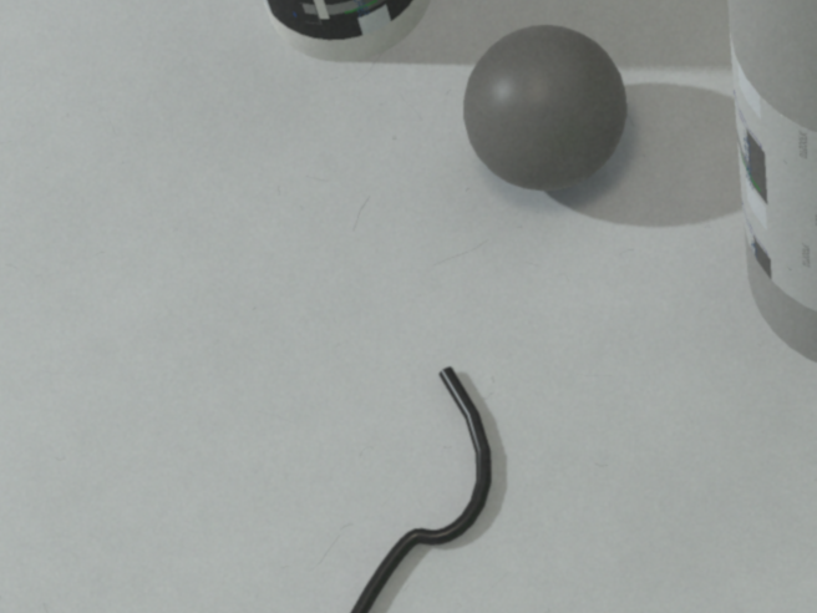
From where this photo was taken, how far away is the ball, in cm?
87
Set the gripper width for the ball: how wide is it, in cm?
5.5
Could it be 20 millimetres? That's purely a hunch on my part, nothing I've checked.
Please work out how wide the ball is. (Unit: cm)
5.5
